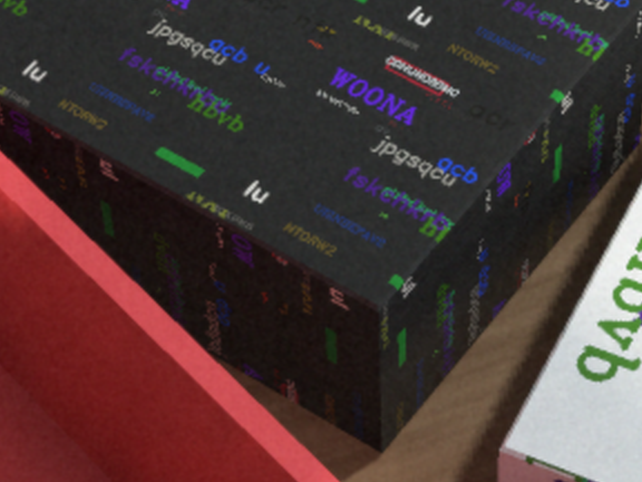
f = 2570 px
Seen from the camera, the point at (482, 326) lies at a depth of 53 centimetres.
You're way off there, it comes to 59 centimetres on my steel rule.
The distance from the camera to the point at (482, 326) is 59 centimetres.
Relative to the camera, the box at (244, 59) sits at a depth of 57.4 centimetres.
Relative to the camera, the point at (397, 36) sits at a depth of 57.7 centimetres.
